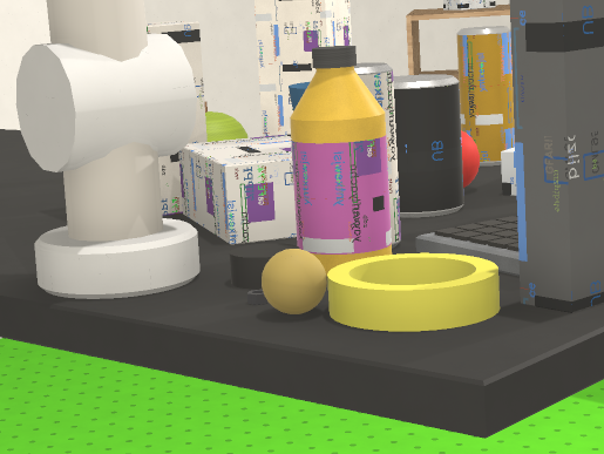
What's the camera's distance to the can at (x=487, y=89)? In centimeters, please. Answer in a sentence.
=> Relative to the camera, the can at (x=487, y=89) sits at a depth of 141.8 cm.
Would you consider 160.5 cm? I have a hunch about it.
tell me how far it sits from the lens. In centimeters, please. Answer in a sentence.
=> The can at (x=487, y=89) has a depth from the camera of 141.8 cm.
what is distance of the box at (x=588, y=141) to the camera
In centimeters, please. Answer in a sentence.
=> The depth of the box at (x=588, y=141) is 84.8 cm.
